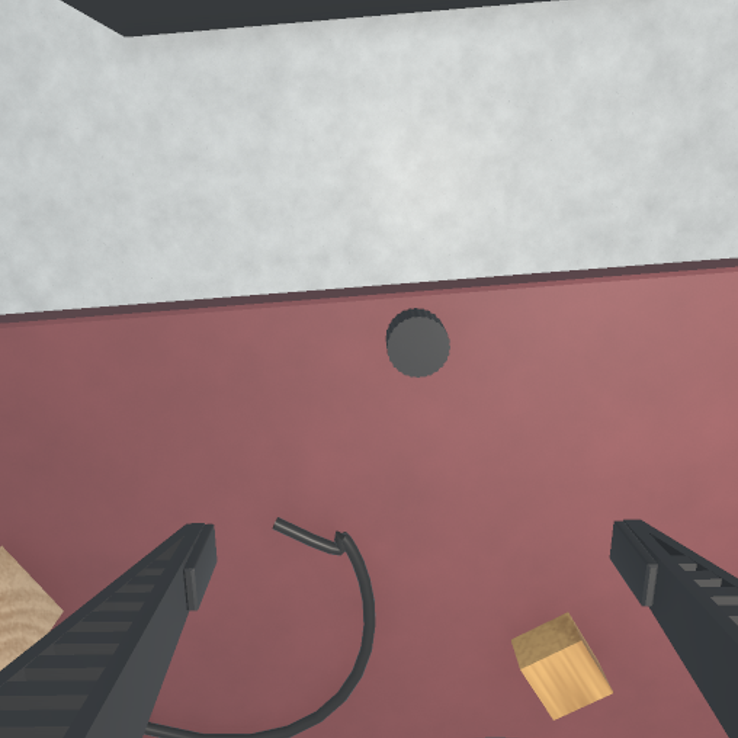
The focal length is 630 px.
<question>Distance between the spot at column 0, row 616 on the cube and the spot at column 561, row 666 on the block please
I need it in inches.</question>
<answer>11.4</answer>
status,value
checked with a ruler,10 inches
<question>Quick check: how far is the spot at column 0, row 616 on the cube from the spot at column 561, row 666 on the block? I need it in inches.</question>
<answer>10</answer>
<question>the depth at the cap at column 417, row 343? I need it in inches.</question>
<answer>9.9</answer>
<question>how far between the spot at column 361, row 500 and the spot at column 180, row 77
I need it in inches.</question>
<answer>36</answer>
